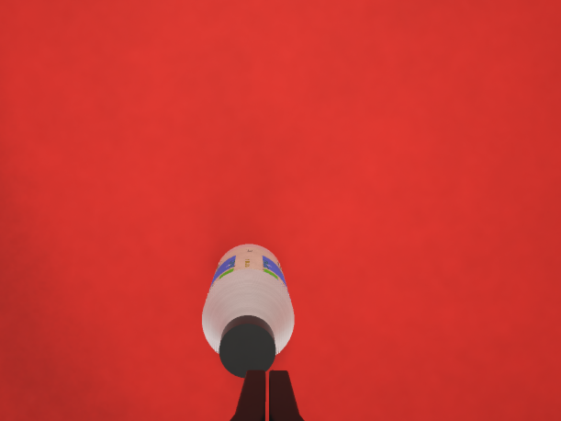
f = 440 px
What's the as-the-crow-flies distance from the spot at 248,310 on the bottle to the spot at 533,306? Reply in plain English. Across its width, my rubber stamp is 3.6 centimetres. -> About 28.8 centimetres apart.
